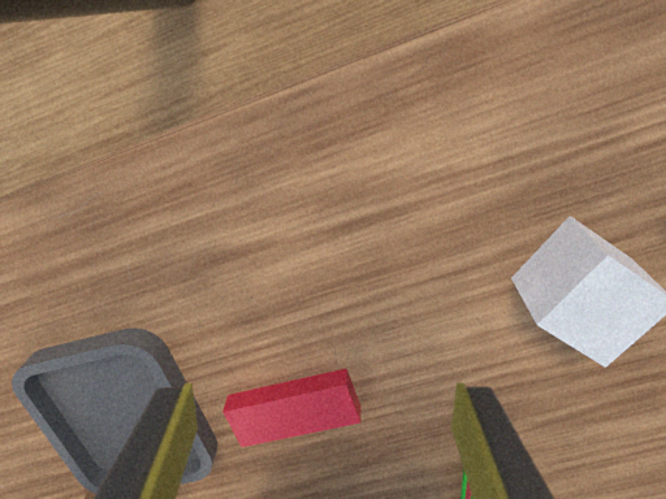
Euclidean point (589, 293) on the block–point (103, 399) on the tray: 0.267 metres
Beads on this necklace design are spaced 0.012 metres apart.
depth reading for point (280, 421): 0.292 metres
